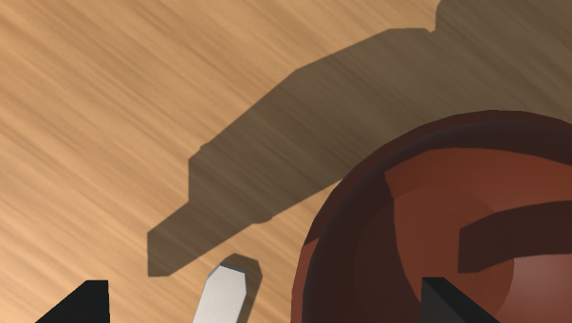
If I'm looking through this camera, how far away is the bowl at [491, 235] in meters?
0.177 m

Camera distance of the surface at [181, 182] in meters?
0.171 m

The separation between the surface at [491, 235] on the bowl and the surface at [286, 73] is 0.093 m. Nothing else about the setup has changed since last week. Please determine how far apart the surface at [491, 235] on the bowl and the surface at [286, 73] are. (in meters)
0.093 m

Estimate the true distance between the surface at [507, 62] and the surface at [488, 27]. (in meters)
0.014 m

